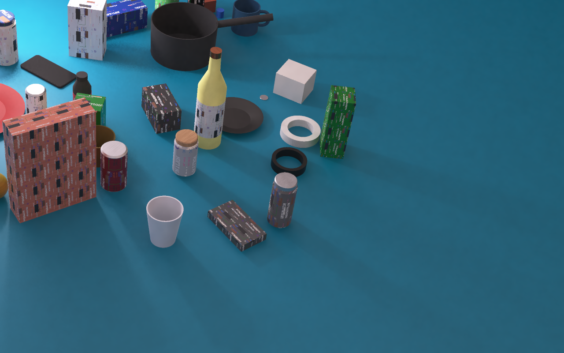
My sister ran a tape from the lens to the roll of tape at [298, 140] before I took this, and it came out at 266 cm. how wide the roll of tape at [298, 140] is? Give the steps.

Distance = 266.0 cm (as stated)
Endpoints: (280, 127), (319, 135)
Size in pixels = √((319 − 280)² + (135 − 127)²) = 40 px
Focal length ≈ 930 px
True size = distance × size in pixels / focal length = 266.0 × 40 / 930 = 11.4 cm
